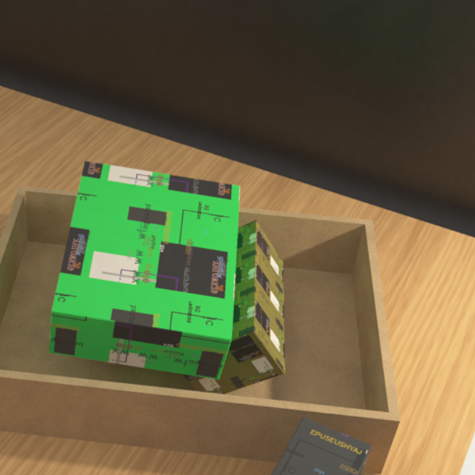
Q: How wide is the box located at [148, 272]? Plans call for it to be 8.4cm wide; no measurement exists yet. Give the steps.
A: Depth: about 86.4 cm
Edge pixels: (64, 256), (234, 283)
Size in pixels = sqrt((234 - 64)^2 + (283 - 256)^2) = 172 px
Focal length: about 920 px
Real size = depth * size in pixels / focal length = 86.4 * 172 / 920 = 16.2 cm
